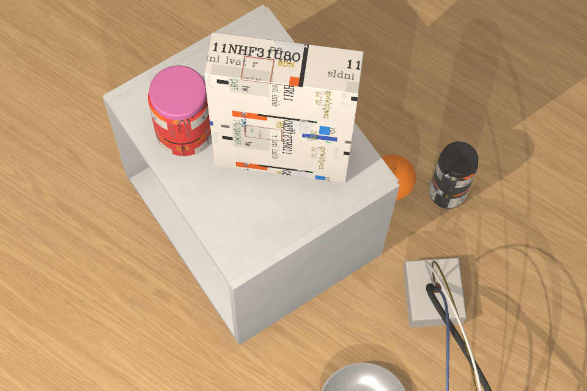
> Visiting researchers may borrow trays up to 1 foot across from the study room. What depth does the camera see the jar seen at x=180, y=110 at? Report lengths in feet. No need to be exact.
5 feet
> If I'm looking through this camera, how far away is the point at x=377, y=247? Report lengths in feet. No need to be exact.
6 feet
